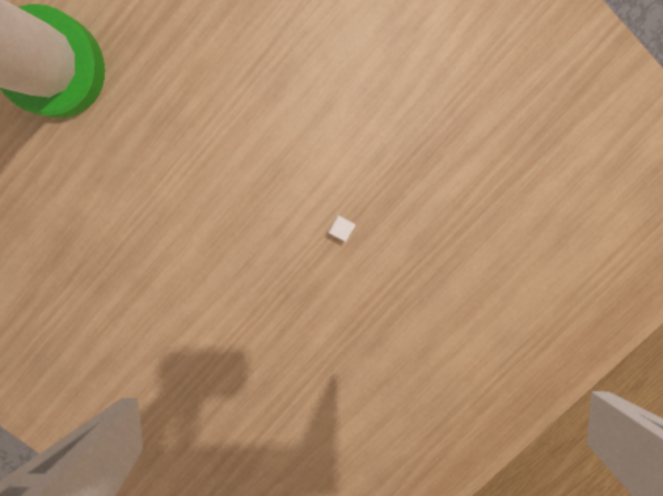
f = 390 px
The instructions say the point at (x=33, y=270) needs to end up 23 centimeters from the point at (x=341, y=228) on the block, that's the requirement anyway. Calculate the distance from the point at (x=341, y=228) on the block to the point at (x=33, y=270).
about 30.4 centimeters
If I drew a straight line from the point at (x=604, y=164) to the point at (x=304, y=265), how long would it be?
about 30.3 centimeters
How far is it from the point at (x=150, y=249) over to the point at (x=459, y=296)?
about 31 centimeters
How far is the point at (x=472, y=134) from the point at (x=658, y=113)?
about 17.4 centimeters
